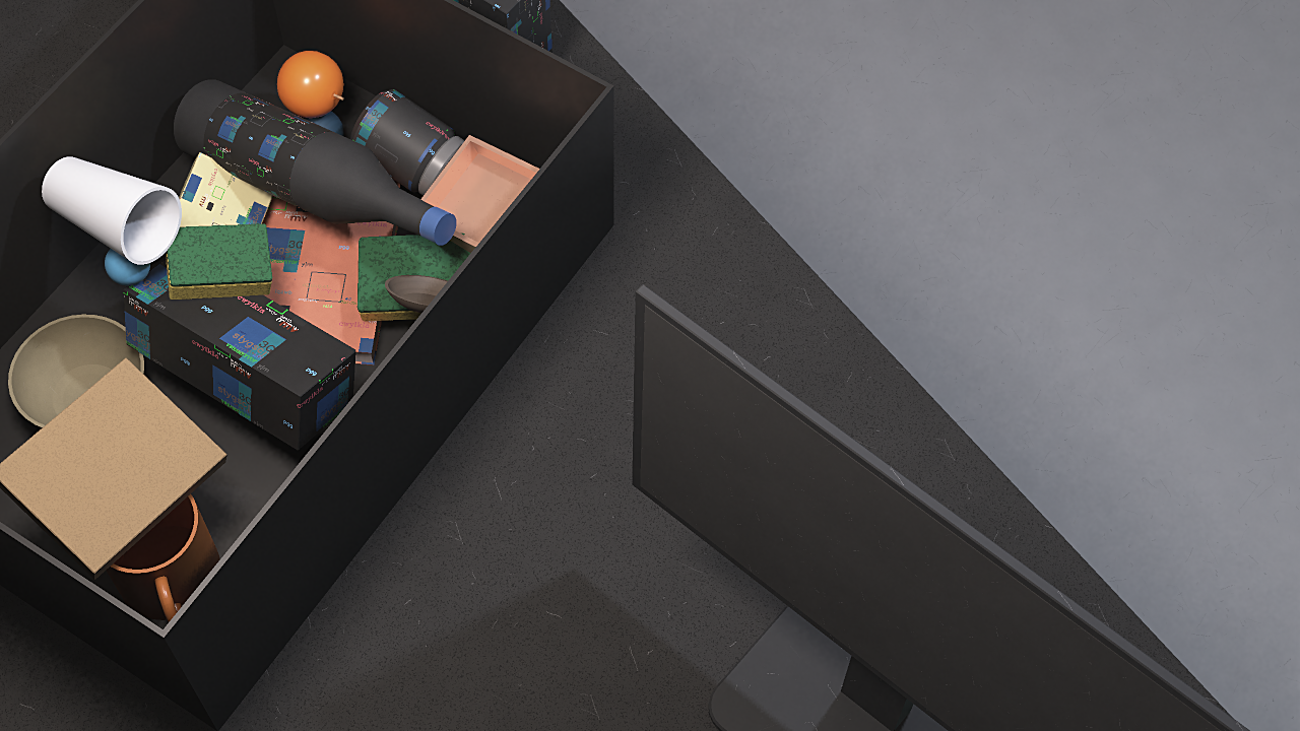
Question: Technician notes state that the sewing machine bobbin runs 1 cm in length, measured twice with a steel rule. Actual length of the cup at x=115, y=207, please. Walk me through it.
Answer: Distance from the camera ~ 165.3 cm
Opposite edges: (41, 189), (175, 233)
Size in the image = sqrt((175 - 41)**2 + (233 - 189)**2) = 141 px
Focal length ~ 1930 px
Real size = distance from the camera * size in the image / focal length = 165.3 * 141 / 1930 = 12.1 cm
